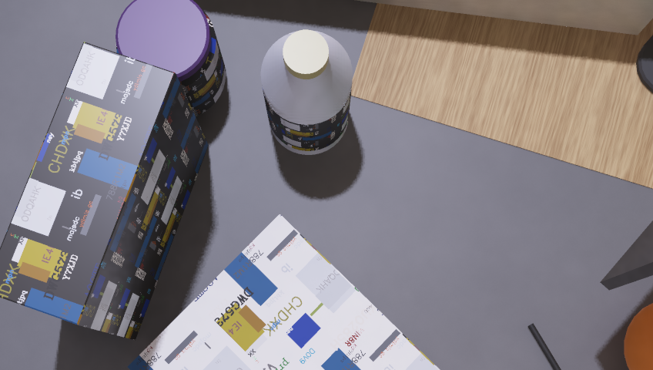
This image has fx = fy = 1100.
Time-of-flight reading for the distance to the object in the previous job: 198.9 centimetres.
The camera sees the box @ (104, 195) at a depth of 66.1 centimetres.
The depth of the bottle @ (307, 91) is 73.9 centimetres.
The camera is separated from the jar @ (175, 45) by 77.8 centimetres.
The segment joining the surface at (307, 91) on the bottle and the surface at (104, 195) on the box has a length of 16 centimetres.
